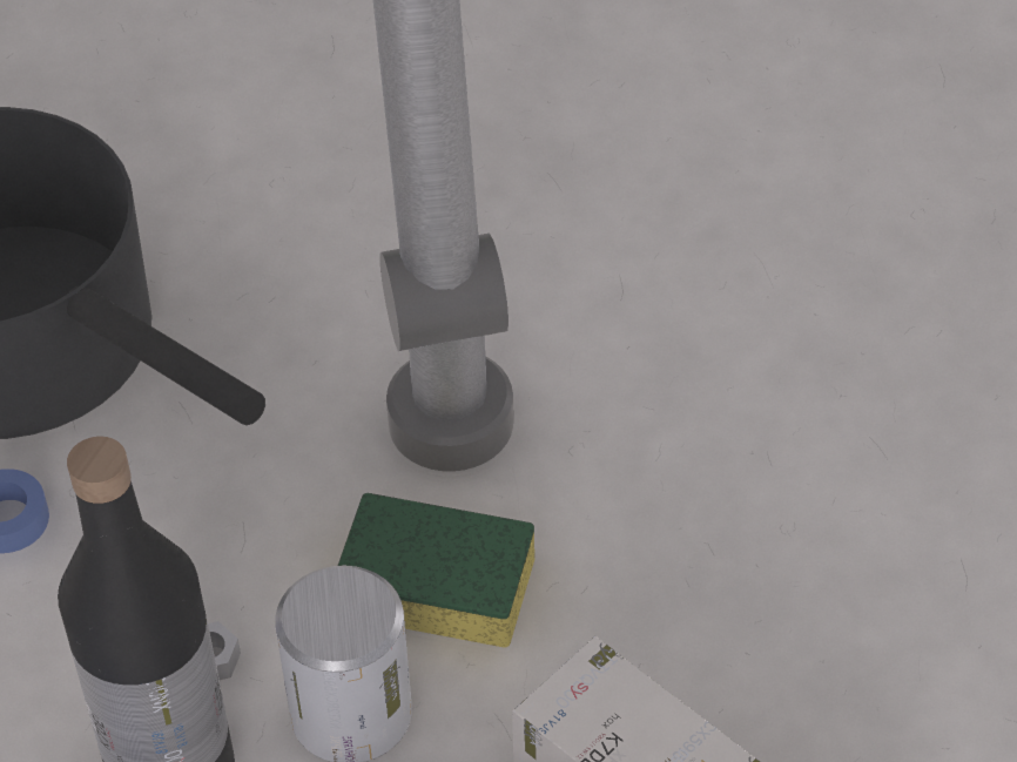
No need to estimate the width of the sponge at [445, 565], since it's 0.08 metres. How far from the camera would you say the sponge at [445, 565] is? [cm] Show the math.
Physical span ≈ 8.0 cm, as given
Edges: (422, 630), (446, 507)
Span in the image = √((446 - 422)² + (630 - 507)²) = 125 px
Focal length ≈ 2450 px
Distance = focal length × physical span / span in the image = 2450 × 8.0 / 125 = 156.8 cm
